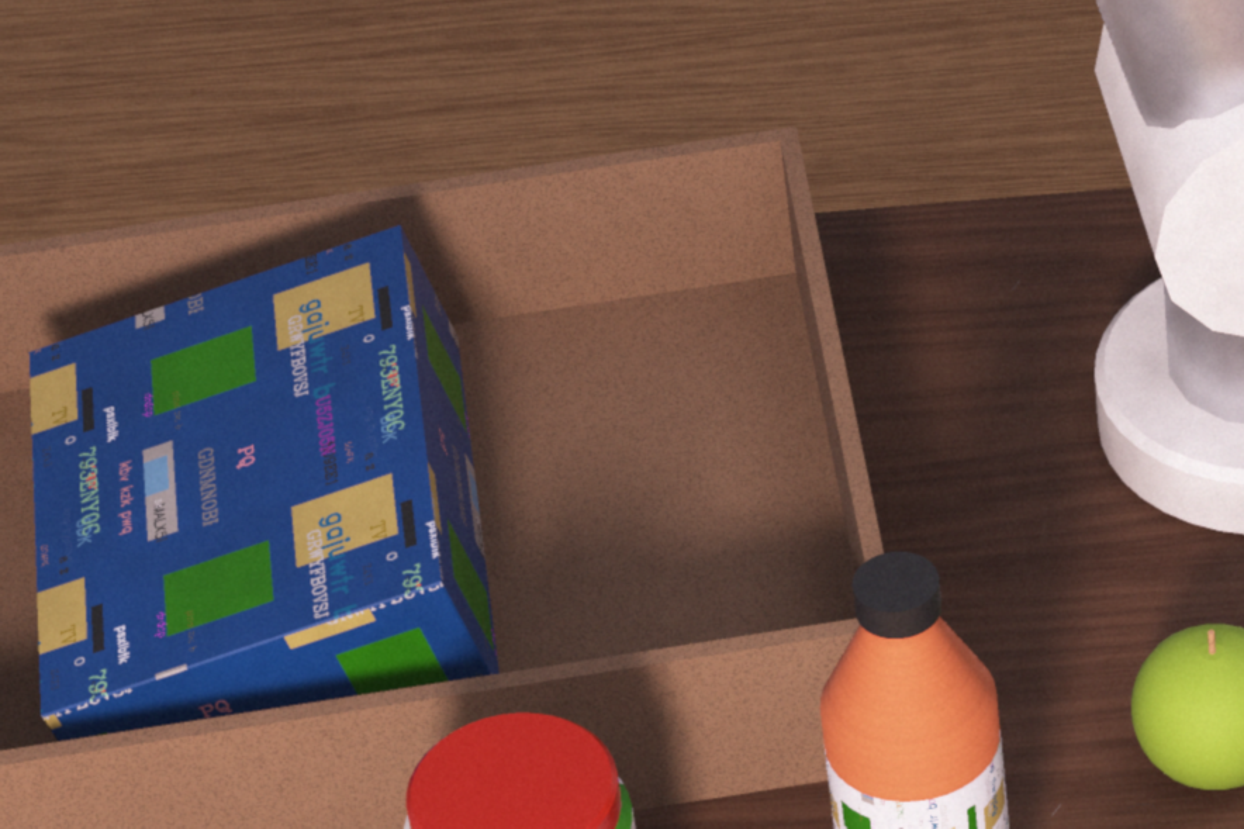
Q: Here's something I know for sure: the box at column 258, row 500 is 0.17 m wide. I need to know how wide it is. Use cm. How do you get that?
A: Actual size ≈ 17.0 cm (your figure)
There's nothing to calculate: the width is 17.0 cm.
